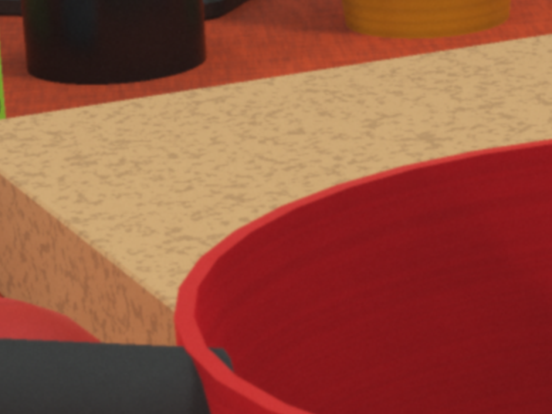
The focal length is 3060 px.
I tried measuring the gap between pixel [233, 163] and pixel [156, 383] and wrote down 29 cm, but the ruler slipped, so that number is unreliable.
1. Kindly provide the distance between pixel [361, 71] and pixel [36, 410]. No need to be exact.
42 cm.
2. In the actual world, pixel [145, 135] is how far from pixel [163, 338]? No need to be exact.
14 cm.
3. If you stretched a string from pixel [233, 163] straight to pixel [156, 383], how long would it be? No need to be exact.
32 cm.
